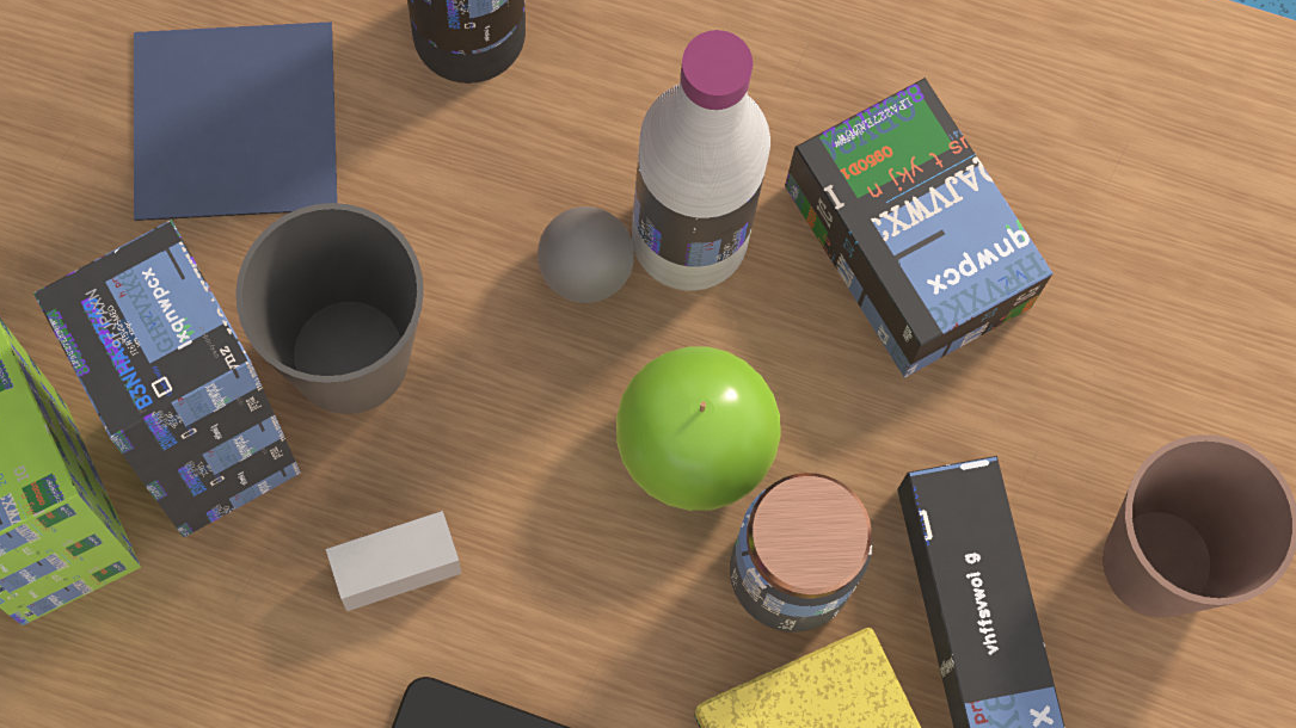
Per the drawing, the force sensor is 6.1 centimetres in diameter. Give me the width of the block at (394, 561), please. I'd put it at 3.1 centimetres.
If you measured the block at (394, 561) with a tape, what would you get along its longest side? 5.8 centimetres end to end.
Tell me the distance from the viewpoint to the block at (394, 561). Maybe 117.1 centimetres.
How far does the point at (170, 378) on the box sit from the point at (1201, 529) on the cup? It's about 51.7 centimetres.
